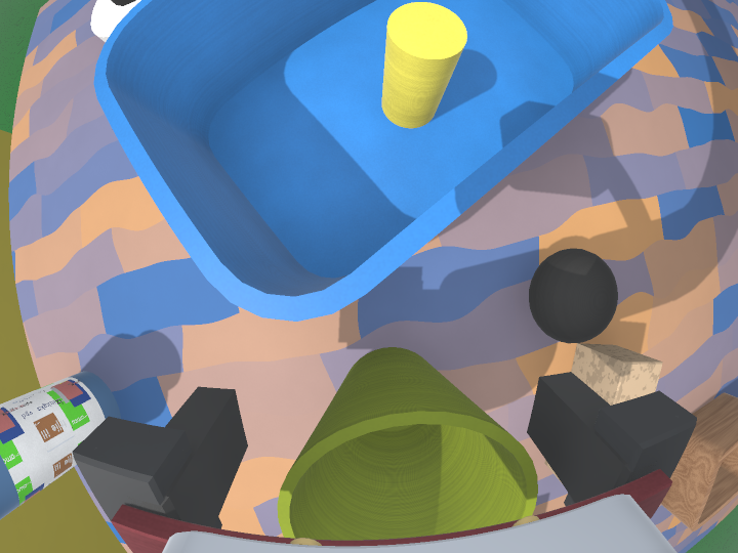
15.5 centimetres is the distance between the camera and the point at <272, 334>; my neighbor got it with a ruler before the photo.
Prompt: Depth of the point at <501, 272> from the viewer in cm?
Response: 15.3

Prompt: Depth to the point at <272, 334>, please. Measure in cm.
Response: 15.5

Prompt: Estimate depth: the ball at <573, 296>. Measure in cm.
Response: 11.5

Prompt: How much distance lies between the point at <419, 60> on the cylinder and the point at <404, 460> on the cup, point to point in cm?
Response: 15.2

